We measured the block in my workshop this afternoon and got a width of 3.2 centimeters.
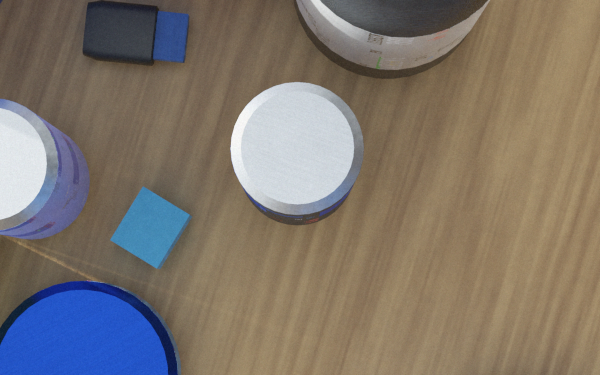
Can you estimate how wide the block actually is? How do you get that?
Real size = 3.2 cm (as stated)
There's nothing to calculate: the width is 3.2 cm.
